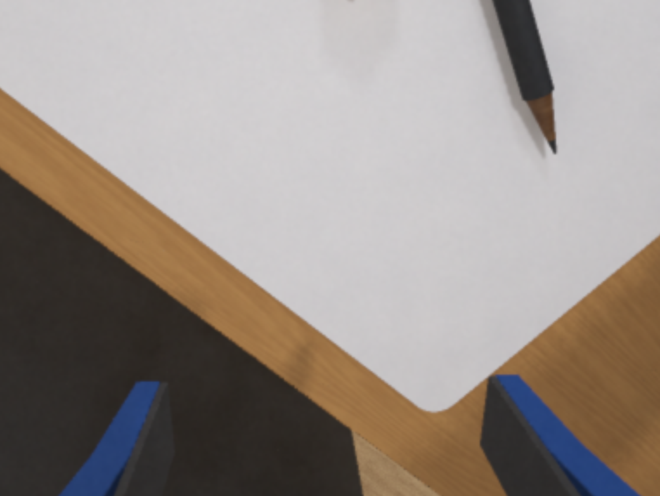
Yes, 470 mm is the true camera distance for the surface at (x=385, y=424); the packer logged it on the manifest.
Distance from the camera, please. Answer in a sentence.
It's 470 mm away.

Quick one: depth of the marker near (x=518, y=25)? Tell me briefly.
Depth: 314 mm.

